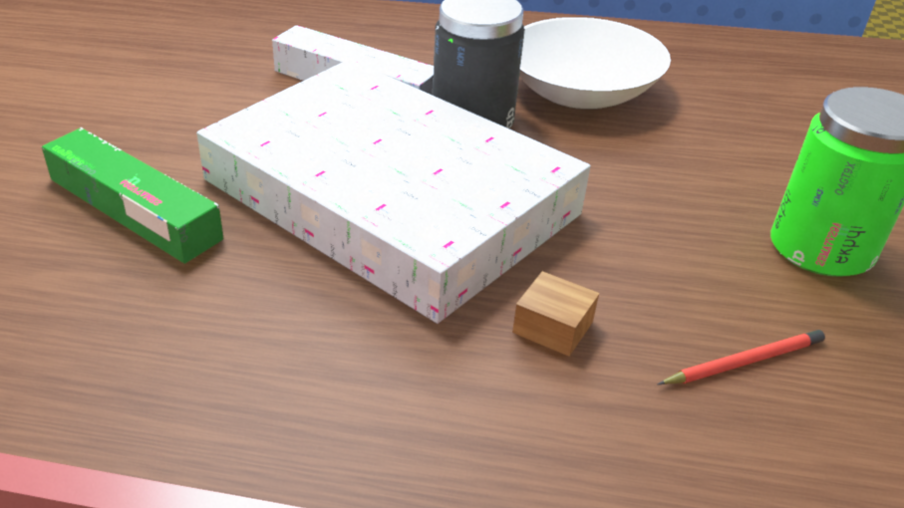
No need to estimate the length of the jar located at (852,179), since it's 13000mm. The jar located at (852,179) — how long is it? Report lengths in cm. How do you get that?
13000mm can't be right, so I'll go by the picture.
Depth ≈ 66.9 cm
Opposite edges: (807, 269), (891, 92)
Size in the image = √((891 - 807)² + (269 - 92)²) = 196 px
Focal length ≈ 870 px
Physical size = depth × size in the image / focal length = 66.9 × 196 / 870 = 15.1 cm
